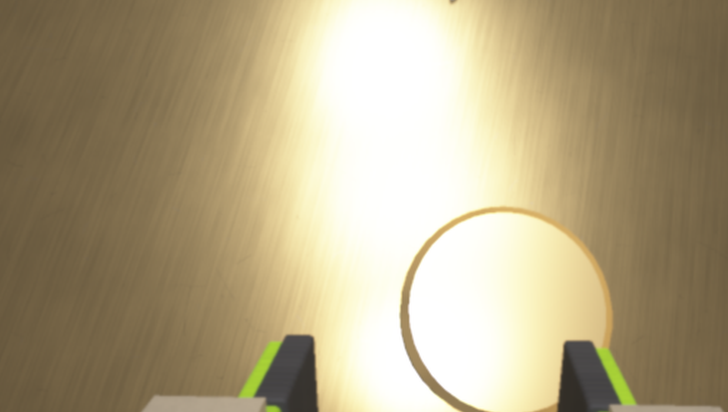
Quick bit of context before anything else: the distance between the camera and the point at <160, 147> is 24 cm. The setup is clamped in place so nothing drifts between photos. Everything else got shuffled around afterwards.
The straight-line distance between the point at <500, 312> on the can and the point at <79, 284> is 15.5 cm.
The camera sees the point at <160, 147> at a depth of 24 cm.
